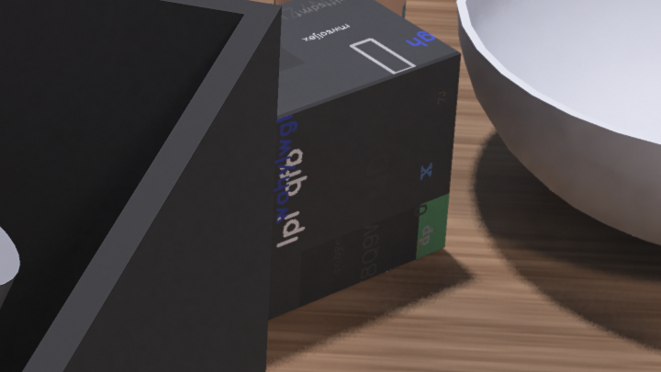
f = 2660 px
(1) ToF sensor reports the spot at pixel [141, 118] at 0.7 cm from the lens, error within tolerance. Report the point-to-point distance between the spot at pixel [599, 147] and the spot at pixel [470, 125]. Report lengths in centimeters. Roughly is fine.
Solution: around 13 cm
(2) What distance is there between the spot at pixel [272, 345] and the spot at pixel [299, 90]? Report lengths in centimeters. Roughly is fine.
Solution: around 8 cm
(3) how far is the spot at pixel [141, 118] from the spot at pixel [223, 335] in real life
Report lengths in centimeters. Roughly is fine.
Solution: around 6 cm
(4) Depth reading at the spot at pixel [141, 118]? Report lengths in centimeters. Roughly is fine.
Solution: It looks closer to 70 cm, so I'd double-check that 0.7 cm.
